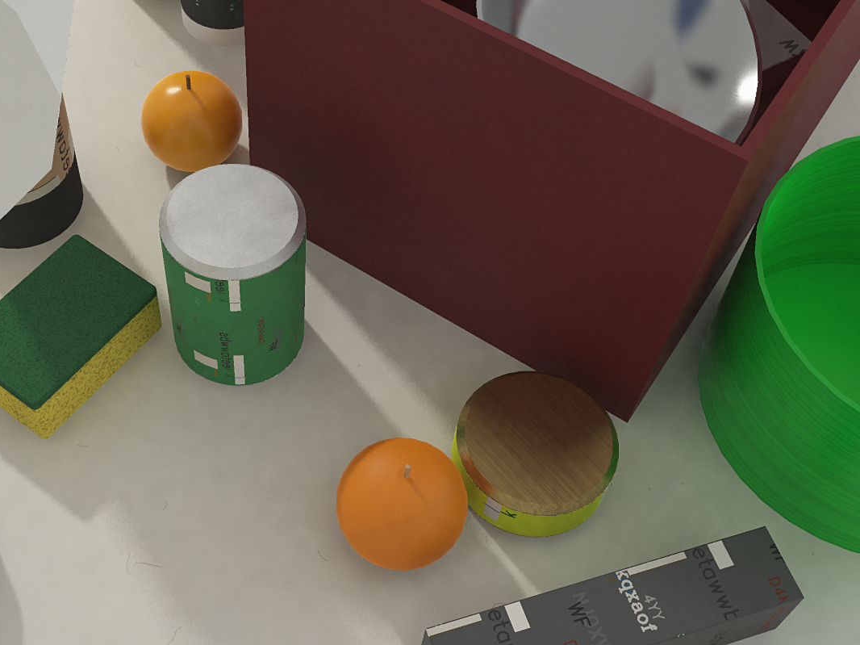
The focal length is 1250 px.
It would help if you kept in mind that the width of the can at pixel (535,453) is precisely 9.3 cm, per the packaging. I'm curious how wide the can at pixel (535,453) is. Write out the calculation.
Physical size ≈ 9.3 cm (from the question)
No estimate is needed, so the answer is 9.3 cm.
